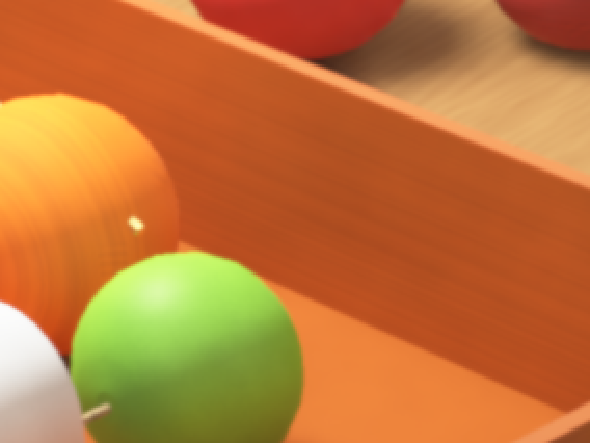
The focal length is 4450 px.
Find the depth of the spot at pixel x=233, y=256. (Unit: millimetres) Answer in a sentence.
The scene depth at the spot at pixel x=233, y=256 is 1330 millimetres.
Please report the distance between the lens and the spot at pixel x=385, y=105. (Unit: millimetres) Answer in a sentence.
The distance from the camera to the spot at pixel x=385, y=105 is 1262 millimetres.
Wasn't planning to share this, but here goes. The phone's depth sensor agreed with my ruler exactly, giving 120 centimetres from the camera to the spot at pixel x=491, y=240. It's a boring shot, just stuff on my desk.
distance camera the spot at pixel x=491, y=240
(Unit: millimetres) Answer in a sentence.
Along the camera's viewing axis, the spot at pixel x=491, y=240 is 1200 millimetres out.
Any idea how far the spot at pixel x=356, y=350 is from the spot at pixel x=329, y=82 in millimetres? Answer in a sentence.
From the spot at pixel x=356, y=350 to the spot at pixel x=329, y=82 it is 75 millimetres.
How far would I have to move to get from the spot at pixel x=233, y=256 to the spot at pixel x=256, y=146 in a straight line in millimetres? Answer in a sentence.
The Euclidean distance from the spot at pixel x=233, y=256 to the spot at pixel x=256, y=146 measures 39 millimetres.
